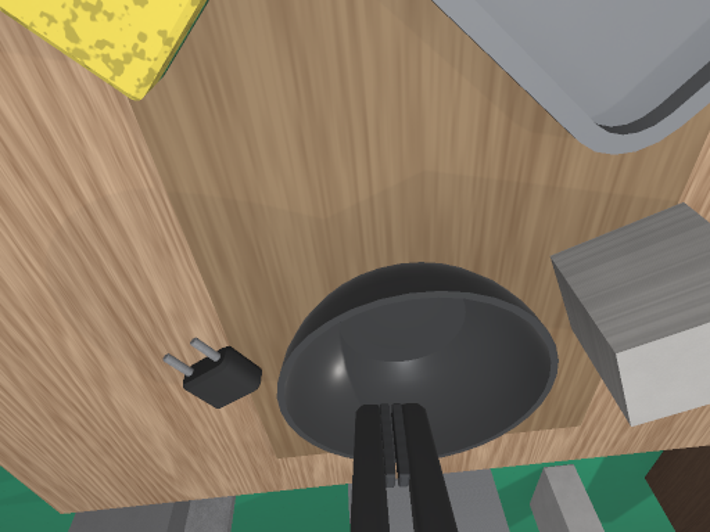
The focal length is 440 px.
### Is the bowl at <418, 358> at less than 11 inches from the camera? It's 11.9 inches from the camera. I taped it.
Nope

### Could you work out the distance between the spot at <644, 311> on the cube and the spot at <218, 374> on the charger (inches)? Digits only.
9.5

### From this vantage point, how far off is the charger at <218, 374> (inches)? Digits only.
10.9

